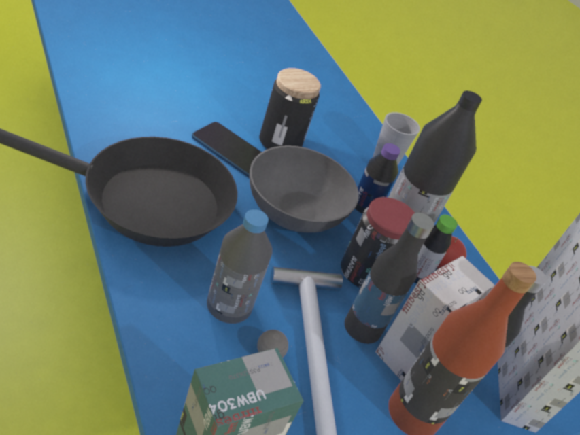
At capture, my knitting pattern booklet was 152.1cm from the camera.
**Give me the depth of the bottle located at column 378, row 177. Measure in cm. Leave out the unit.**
108.7

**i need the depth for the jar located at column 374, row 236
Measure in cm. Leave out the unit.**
93.4

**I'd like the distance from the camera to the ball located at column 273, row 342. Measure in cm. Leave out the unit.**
84.1

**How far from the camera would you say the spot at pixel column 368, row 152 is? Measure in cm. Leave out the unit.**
129.3

